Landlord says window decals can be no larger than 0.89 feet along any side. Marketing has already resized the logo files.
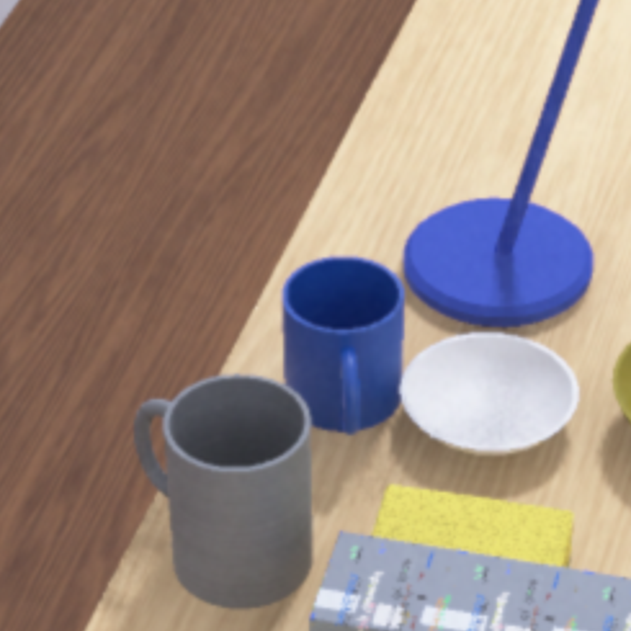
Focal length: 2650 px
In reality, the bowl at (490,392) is 0.4 feet wide.
